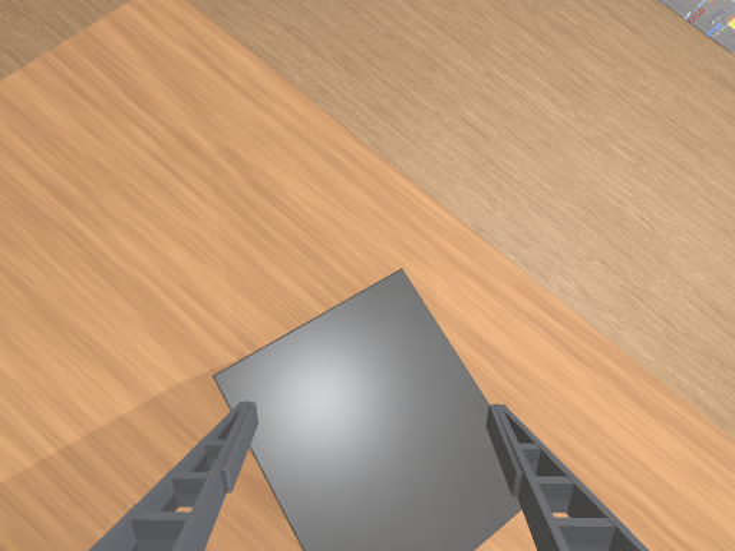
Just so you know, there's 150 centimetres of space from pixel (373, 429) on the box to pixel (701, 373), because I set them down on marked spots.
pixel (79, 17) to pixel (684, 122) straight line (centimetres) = 222
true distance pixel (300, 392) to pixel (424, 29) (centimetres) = 163.5
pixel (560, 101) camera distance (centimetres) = 148.9
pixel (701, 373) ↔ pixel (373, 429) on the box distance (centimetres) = 150
